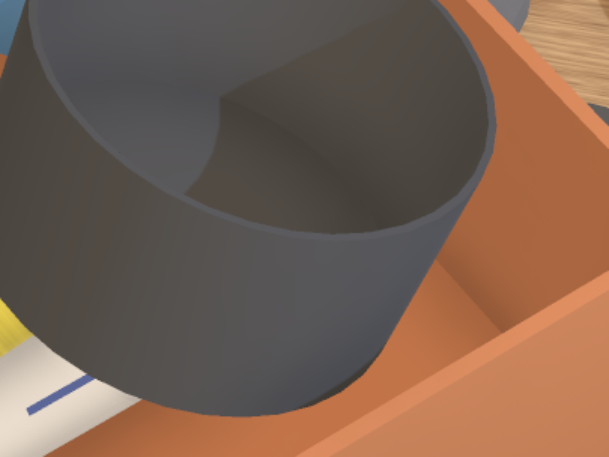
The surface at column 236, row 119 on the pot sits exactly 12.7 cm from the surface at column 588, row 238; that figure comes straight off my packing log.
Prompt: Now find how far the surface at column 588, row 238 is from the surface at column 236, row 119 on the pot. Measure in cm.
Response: 12.7

